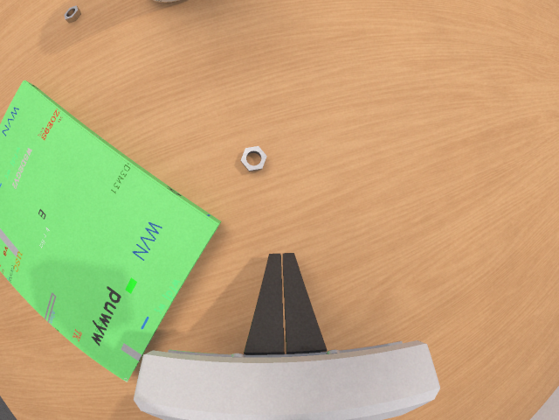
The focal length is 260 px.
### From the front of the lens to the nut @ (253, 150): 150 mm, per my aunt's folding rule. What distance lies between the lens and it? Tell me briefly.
150 mm, as you mentioned.

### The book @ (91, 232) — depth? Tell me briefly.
129 mm.

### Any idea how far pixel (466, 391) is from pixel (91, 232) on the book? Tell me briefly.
It comes to 381 mm.

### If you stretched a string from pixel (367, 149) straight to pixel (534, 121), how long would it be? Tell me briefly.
It comes to 251 mm.

